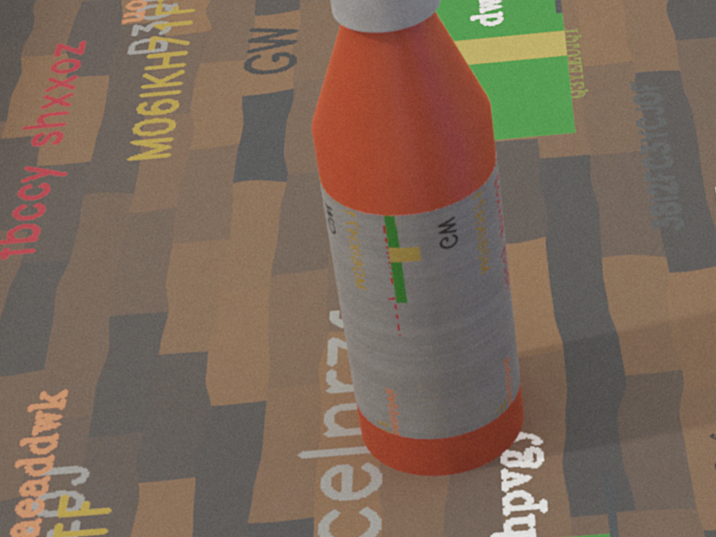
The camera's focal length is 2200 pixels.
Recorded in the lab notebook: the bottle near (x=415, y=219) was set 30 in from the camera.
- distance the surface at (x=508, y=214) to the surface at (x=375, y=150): 9 in
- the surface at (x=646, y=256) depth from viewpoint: 37 in
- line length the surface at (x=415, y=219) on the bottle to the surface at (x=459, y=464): 5 in
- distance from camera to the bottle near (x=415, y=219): 30 in
